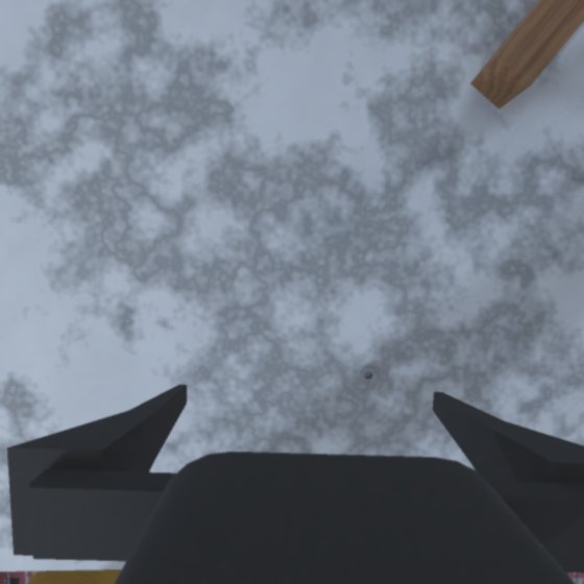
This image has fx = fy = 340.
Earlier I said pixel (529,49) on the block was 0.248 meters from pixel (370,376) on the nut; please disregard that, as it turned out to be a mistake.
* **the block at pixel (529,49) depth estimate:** 0.215 meters.
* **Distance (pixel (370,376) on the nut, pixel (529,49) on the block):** 0.239 meters.
